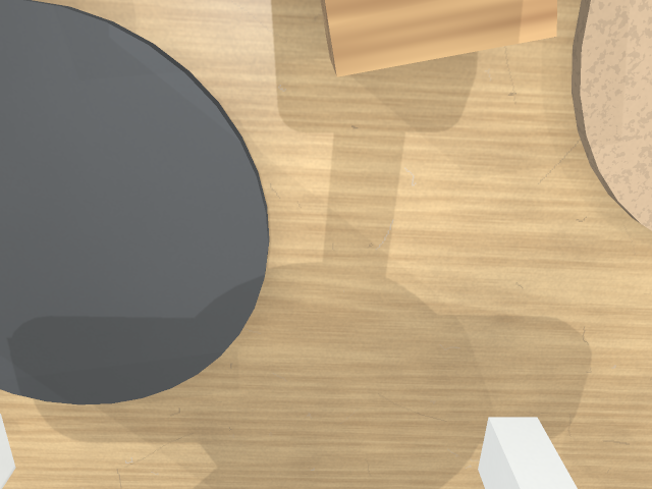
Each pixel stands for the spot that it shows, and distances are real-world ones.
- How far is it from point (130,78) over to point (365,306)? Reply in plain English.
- Roughly 7.5 centimetres.
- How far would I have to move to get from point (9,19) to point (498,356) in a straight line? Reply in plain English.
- 13.5 centimetres
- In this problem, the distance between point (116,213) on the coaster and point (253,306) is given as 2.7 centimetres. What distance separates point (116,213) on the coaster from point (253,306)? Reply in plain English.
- From what you told me, 2.7 centimetres.
